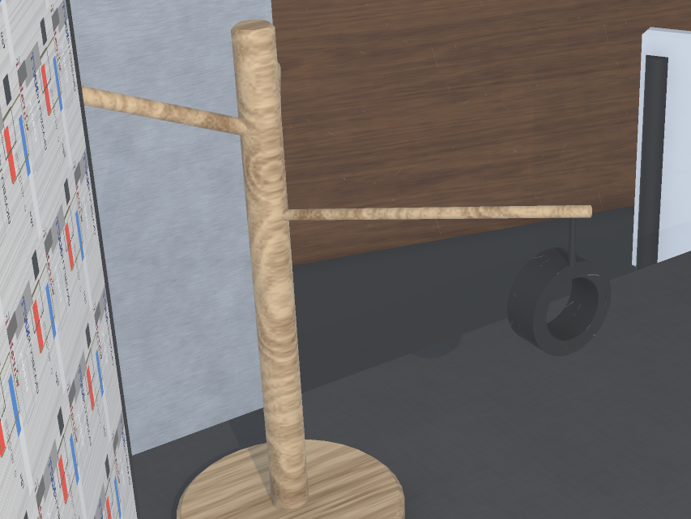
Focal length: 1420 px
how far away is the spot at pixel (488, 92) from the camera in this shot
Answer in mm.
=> 3081 millimetres
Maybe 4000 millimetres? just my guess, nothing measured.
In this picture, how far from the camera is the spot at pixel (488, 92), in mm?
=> 3081 millimetres
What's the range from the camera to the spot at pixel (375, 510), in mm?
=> 796 millimetres
